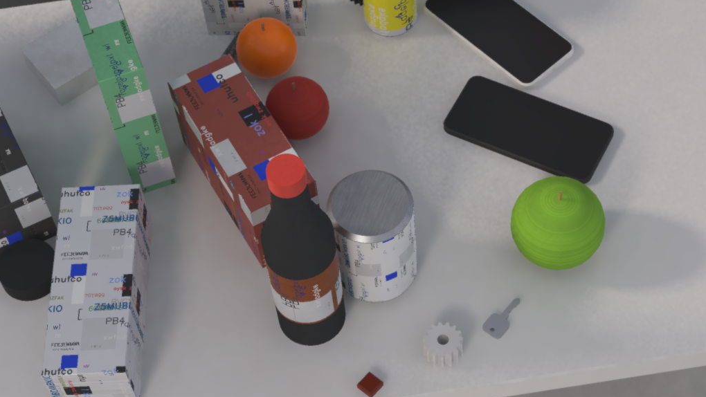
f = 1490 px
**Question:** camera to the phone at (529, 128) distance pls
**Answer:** About 141 cm.

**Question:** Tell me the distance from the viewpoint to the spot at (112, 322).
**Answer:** About 126 cm.

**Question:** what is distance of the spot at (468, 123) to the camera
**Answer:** About 142 cm.

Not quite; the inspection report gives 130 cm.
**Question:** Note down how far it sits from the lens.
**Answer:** 130 cm.

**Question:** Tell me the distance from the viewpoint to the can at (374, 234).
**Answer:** About 113 cm.

